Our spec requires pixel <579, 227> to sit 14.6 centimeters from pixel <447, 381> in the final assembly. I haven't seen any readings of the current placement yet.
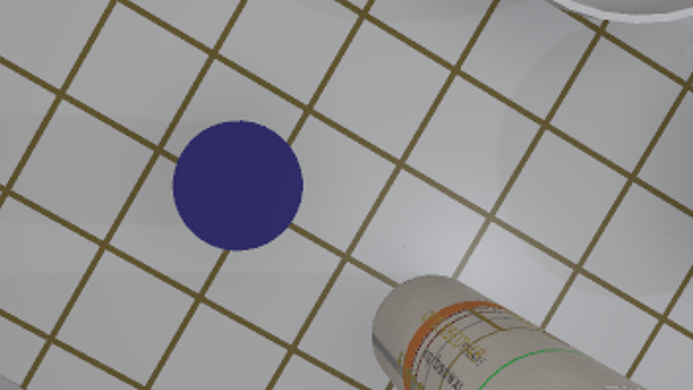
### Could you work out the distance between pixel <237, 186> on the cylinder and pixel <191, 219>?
1.9 centimeters

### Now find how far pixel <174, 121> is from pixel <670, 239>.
23 centimeters

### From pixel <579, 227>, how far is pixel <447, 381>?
13.1 centimeters

